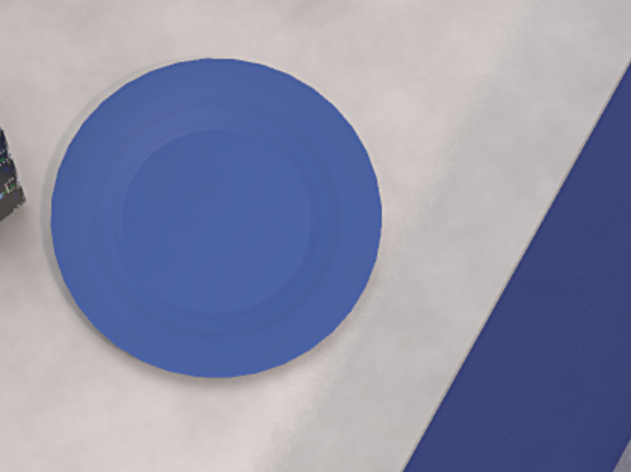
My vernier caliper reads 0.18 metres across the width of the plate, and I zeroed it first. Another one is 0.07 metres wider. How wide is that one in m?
0.25
